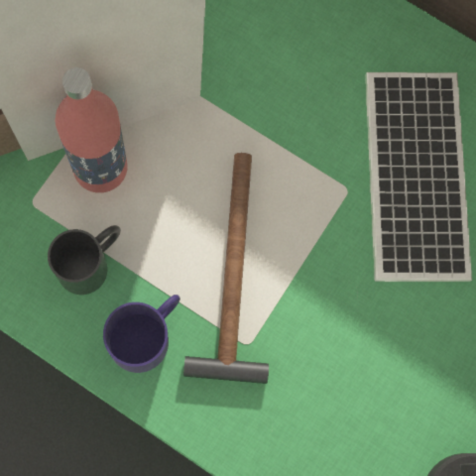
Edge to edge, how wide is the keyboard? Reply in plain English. Around 0.13 m across.
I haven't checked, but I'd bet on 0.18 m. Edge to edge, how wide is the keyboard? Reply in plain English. I'd put it at 0.13 m.
